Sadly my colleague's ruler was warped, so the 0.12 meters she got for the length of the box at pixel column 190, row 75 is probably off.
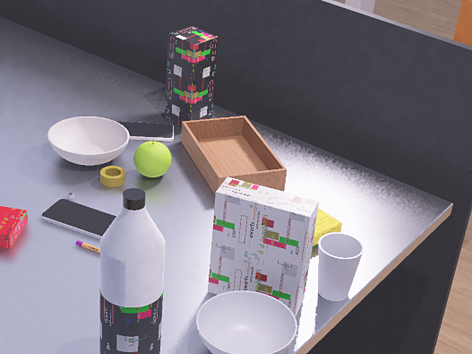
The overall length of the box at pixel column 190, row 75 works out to 0.2 meters.
